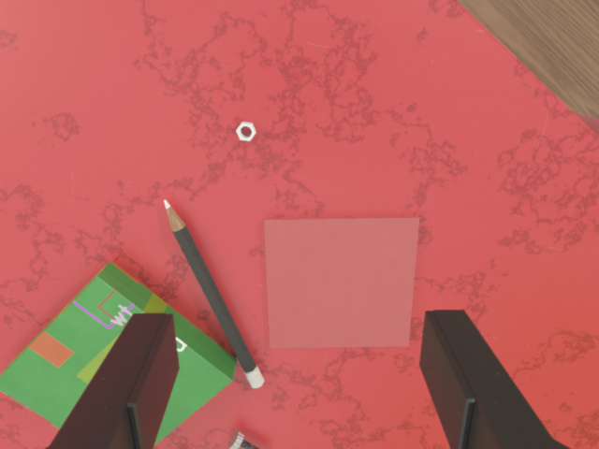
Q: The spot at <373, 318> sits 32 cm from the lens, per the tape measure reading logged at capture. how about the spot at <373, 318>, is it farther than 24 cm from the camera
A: yep
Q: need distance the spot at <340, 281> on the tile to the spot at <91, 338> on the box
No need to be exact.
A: 16 cm
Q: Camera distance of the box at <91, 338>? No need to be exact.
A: 30 cm
